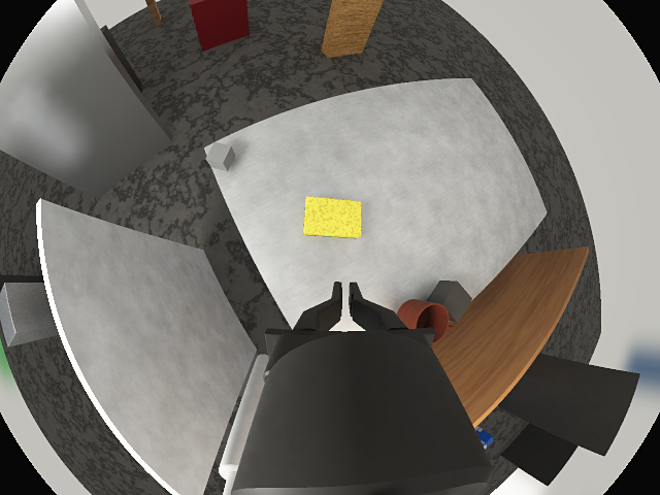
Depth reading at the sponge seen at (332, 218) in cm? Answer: 42.3 cm
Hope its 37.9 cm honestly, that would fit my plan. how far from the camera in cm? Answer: 42.3 cm
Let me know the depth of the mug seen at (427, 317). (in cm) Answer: 46.4 cm
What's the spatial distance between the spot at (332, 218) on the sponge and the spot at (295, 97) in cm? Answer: 139.2 cm
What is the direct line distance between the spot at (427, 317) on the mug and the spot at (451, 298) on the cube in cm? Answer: 7.7 cm
